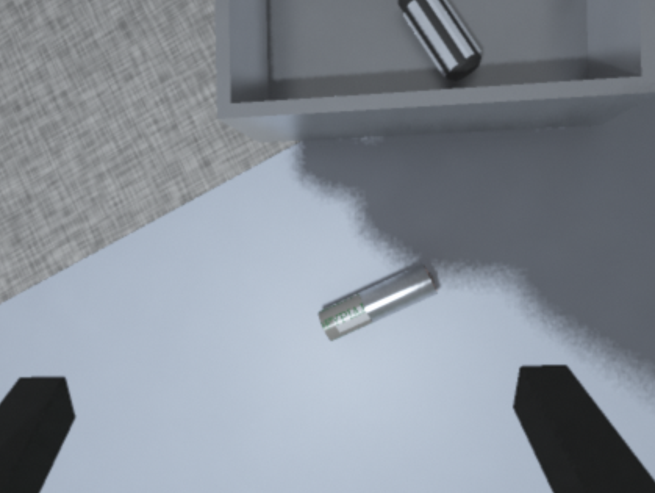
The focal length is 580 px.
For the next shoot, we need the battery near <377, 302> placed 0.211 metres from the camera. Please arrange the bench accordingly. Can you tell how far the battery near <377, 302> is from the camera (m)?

Roughly 0.319 metres.

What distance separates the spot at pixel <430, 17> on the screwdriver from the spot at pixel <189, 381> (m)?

Roughly 0.249 metres.

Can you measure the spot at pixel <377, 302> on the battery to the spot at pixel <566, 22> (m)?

Roughly 0.18 metres.

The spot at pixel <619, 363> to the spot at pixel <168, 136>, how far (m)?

Roughly 0.286 metres.

